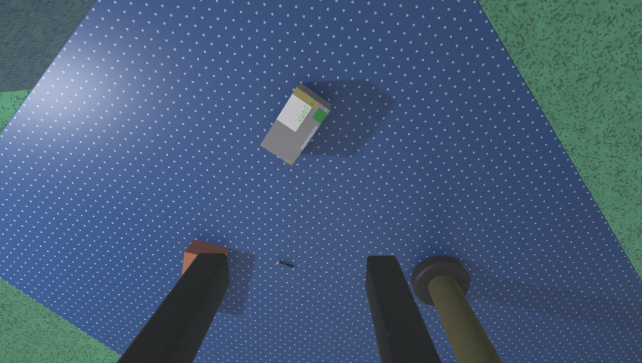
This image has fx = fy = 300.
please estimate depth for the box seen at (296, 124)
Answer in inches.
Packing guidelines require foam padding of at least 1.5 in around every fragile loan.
13.6 in.
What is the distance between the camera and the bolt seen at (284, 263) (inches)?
About 18.9 in from the camera.
